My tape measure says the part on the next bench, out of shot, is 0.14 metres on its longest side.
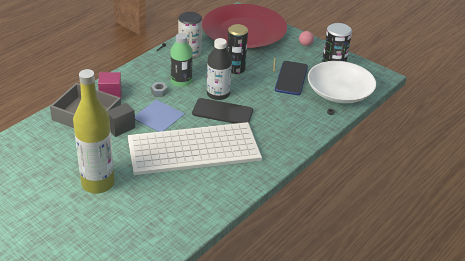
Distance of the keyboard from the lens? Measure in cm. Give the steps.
Physical span ~ 29.9 cm
Edges: (130, 155), (255, 141)
Span in the image = sqrt((255 - 130)**2 + (155 - 141)**2) = 126 px
Focal length ~ 670 px
Depth = focal length * physical span / span in the image = 670 * 29.9 / 126 = 159.0 cm
